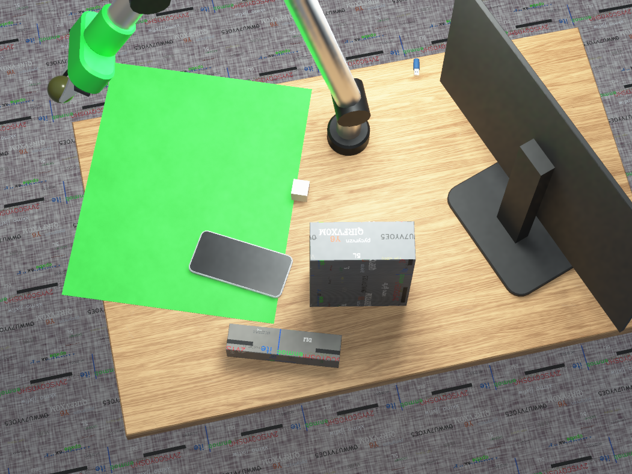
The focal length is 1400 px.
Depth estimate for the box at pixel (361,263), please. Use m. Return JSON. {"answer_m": 2.07}
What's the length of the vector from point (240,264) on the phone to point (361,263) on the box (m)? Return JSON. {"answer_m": 0.27}
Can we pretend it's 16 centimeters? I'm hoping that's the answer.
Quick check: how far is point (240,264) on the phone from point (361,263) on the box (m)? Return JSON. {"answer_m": 0.27}
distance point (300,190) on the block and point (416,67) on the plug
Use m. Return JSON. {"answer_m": 0.31}
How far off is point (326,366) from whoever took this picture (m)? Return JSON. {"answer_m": 2.21}
